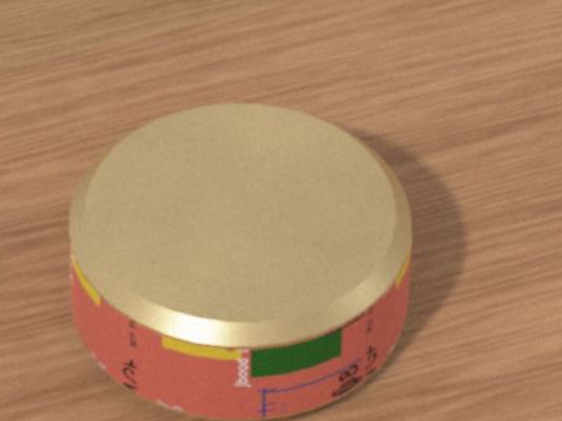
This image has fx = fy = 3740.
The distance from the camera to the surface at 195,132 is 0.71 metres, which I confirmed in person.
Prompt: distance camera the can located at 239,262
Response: 0.686 metres

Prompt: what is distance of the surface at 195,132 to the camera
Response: 0.71 metres

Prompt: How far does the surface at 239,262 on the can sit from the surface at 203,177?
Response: 0.023 metres

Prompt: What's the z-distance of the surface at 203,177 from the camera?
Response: 0.701 metres

